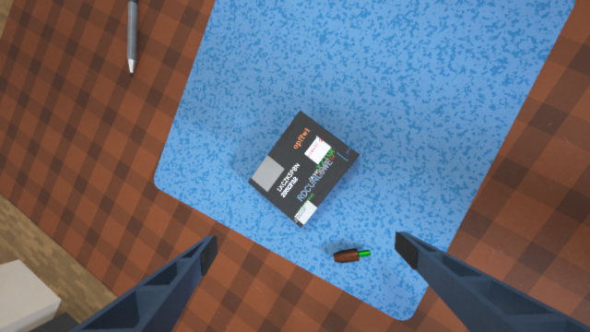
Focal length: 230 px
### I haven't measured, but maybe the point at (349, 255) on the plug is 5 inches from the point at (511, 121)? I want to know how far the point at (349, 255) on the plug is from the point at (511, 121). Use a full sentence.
The Euclidean distance from the point at (349, 255) on the plug to the point at (511, 121) measures 6.9 inches.

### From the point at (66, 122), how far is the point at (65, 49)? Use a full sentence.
The distance from the point at (66, 122) to the point at (65, 49) is 3.8 inches.

